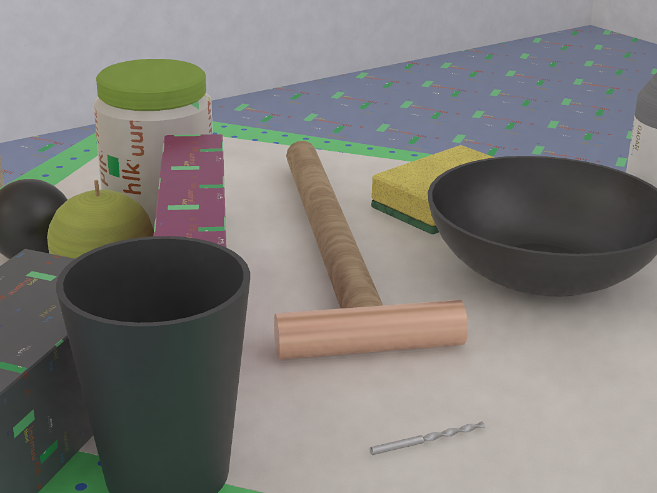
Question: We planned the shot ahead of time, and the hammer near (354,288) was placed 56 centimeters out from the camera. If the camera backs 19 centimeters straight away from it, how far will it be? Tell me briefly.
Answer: That would be 75 centimeters.

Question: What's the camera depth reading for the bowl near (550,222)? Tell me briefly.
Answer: The bowl near (550,222) is at a depth of 66.4 centimeters.

